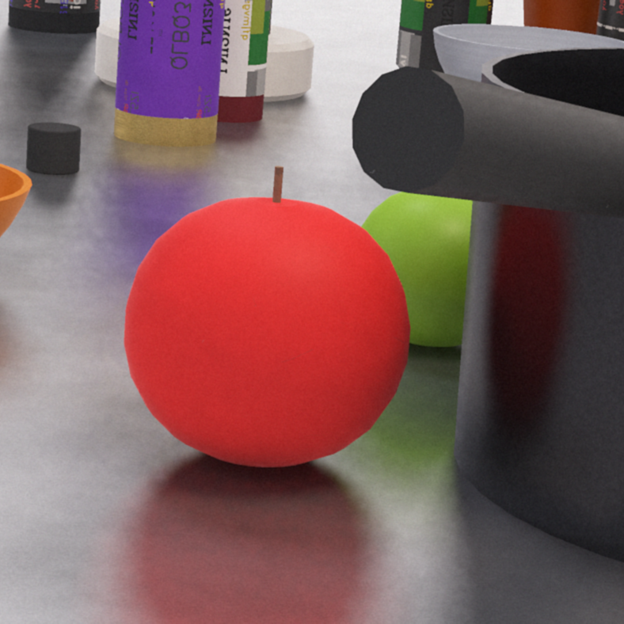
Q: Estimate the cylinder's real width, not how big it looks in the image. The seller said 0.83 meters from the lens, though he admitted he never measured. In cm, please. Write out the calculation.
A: Distance ≈ 96.8 cm
Edges: (27, 147), (79, 149)
Apparent size = √((79 − 27)² + (149 − 147)²) = 52 px
Focal length ≈ 2020 px
Physical size = distance × apparent size / focal length = 96.8 × 52 / 2020 = 2.5 cm
